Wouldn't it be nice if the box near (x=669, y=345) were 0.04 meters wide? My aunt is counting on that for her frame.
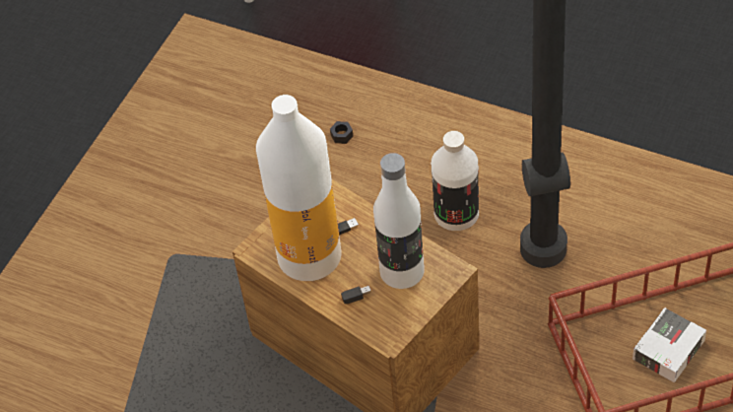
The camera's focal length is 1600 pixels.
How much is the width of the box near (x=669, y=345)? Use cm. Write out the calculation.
Depth ≈ 227.6 cm
Edges: (648, 329), (690, 360)
Span in pixels = sqrt((690 - 648)^2 + (360 - 329)^2) = 52 px
True span = depth * span in pixels / focal length = 227.6 * 52 / 1600 = 7.4 cm
